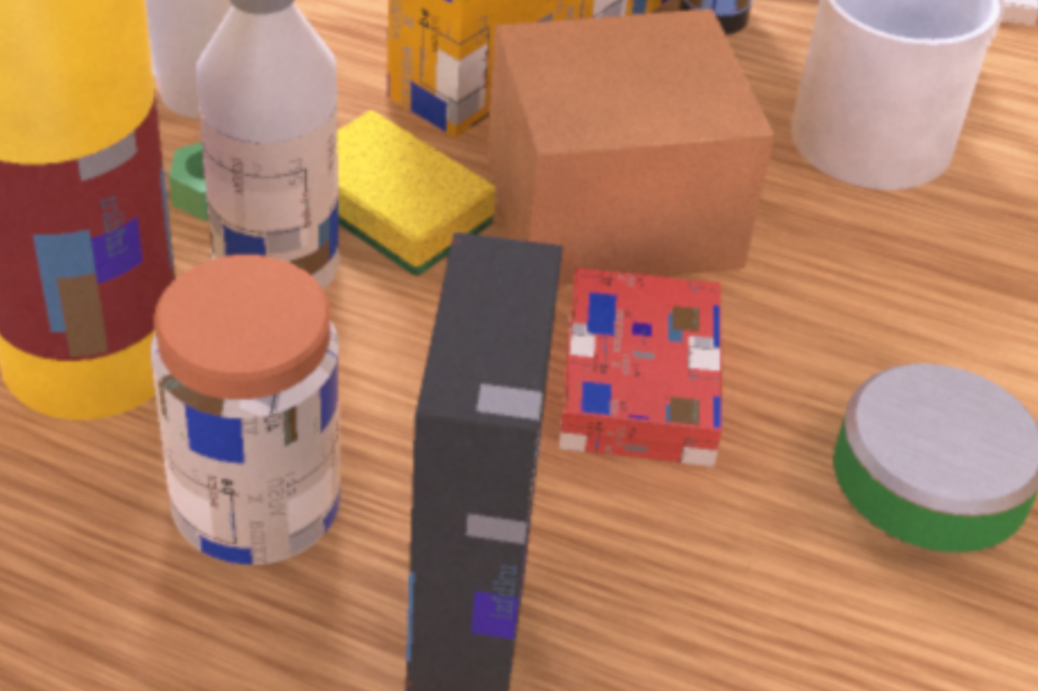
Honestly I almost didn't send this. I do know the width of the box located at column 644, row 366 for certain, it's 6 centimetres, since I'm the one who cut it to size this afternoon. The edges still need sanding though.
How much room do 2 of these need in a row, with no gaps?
12 centimetres.
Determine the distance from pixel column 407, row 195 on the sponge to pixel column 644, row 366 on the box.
Approximately 14 centimetres.
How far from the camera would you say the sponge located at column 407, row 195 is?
Approximately 72 centimetres.
